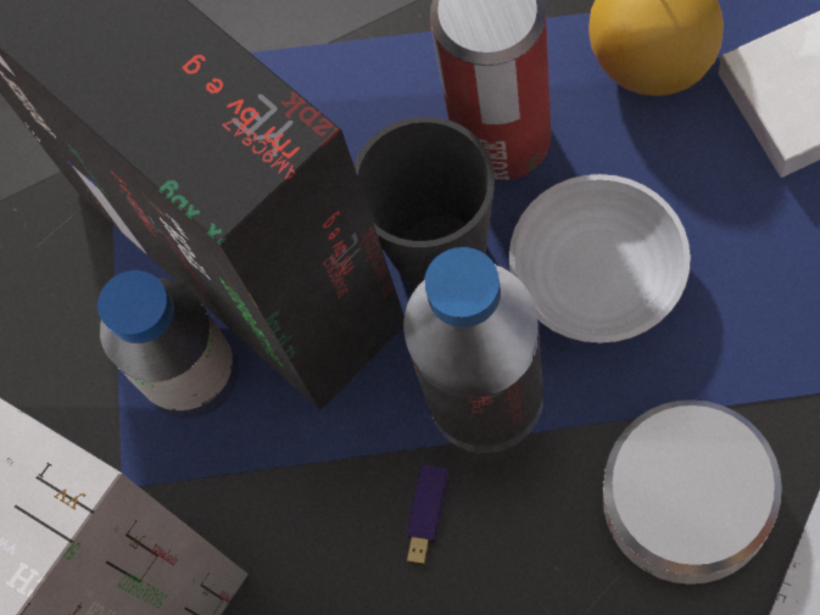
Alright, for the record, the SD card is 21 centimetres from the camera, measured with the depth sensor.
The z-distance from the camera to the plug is 72 centimetres.
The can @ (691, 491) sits 70 centimetres from the camera.
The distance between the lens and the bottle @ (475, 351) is 62 centimetres.
